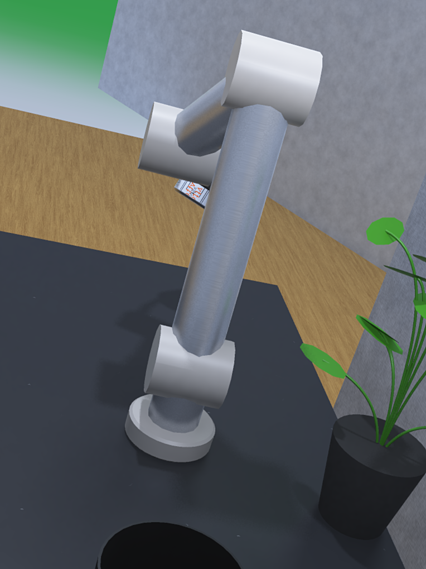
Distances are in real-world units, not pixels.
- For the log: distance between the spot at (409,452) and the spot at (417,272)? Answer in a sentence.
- The segment joining the spot at (409,452) and the spot at (417,272) has a length of 0.7m.
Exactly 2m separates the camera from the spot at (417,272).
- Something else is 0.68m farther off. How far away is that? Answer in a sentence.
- That comes to 2.68m.
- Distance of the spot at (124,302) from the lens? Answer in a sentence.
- The spot at (124,302) sits 1.82m from the camera.
